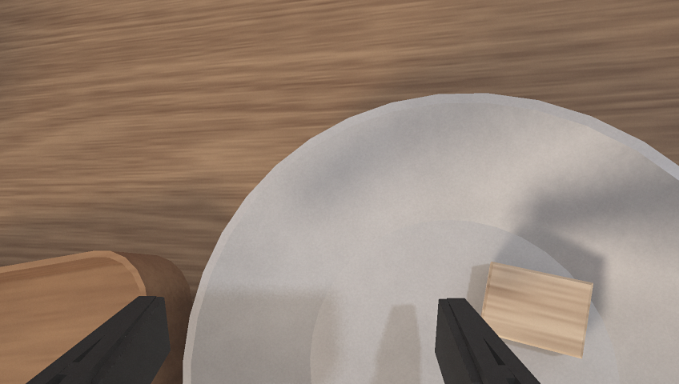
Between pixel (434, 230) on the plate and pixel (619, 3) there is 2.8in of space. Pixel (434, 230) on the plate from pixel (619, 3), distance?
2.8in.
